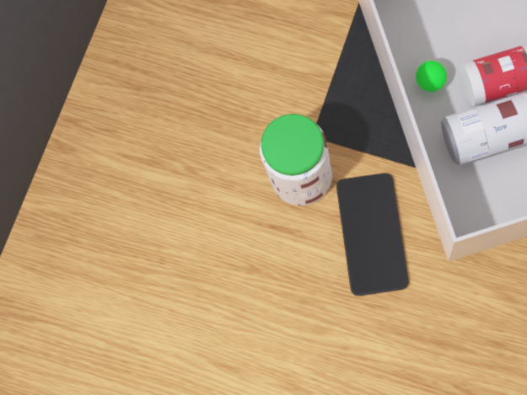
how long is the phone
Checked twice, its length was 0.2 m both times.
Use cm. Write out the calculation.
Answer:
Physical size ≈ 20.0 cm (as stated)
No estimate is needed, so the answer is 20.0 cm.
